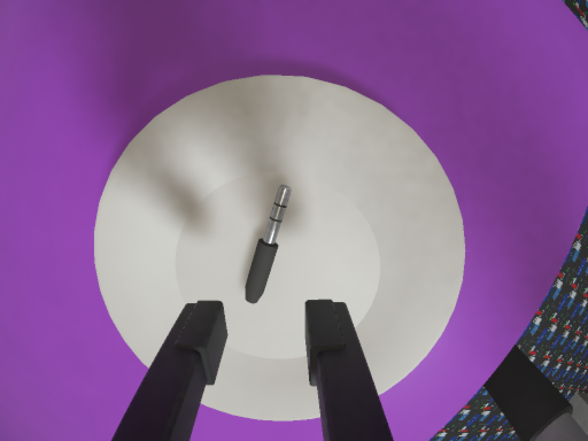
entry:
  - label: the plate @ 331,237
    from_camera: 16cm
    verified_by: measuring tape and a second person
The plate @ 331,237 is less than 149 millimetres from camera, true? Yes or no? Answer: No
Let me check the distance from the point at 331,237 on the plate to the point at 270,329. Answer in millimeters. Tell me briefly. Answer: I get 71 millimetres.
